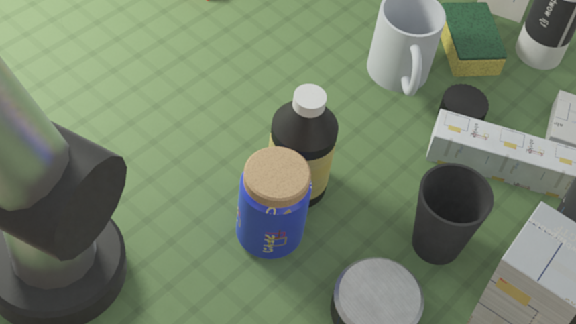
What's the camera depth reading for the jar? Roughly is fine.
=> Roughly 79 centimetres.
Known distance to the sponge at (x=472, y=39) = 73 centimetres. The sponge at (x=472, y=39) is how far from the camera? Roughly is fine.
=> Using the given value, 73 centimetres.
